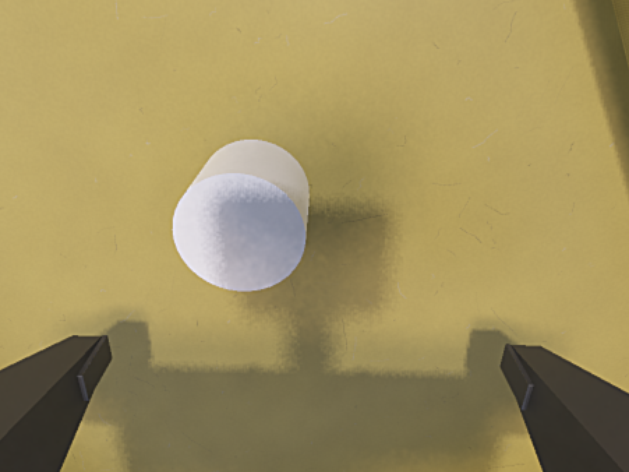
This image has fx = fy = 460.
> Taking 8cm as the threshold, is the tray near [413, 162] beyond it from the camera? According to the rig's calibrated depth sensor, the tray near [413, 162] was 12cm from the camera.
Yes.
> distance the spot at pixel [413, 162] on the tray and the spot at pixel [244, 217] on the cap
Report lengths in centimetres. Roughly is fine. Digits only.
5
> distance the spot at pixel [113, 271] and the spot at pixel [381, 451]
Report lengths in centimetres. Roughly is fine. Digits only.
12
